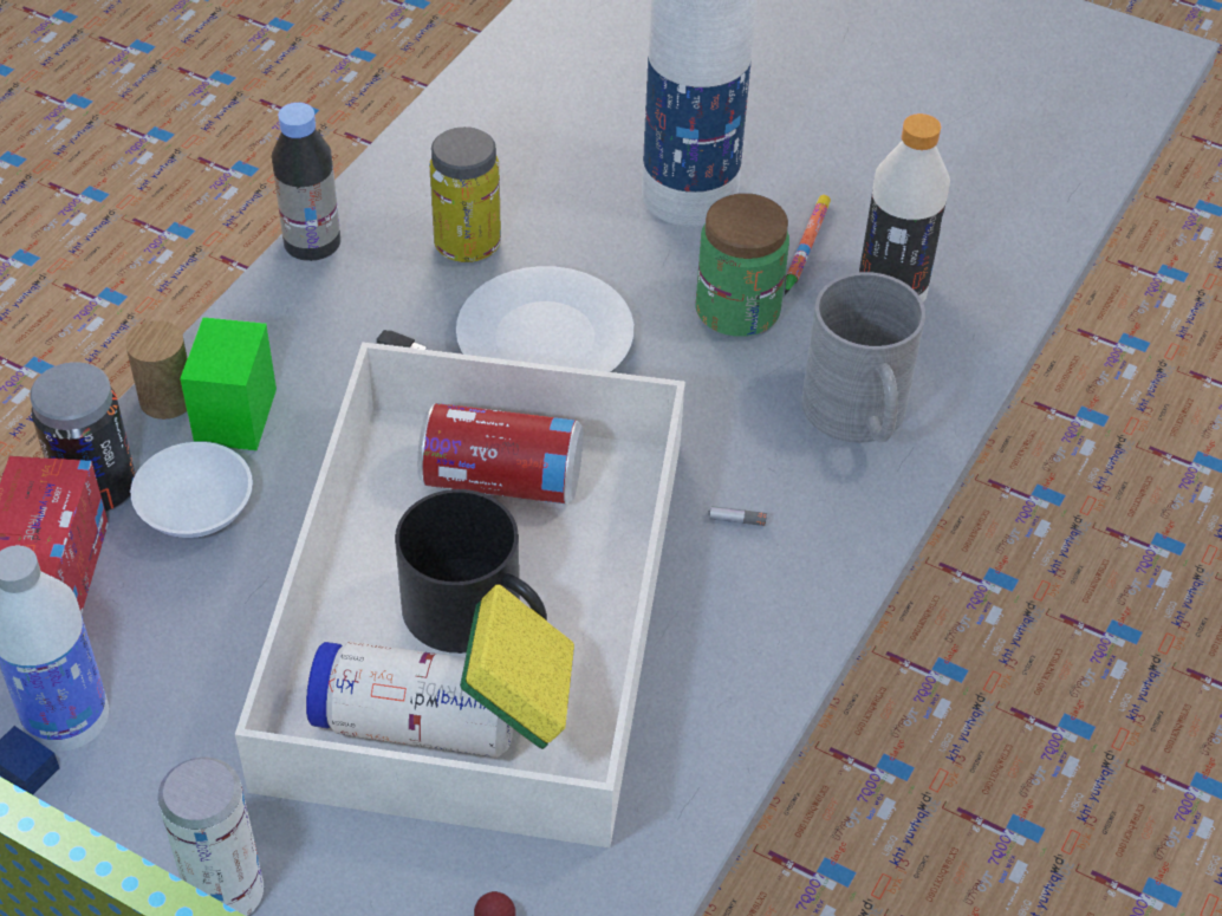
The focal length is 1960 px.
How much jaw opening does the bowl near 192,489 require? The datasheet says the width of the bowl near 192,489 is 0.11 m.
0.11 m wide.
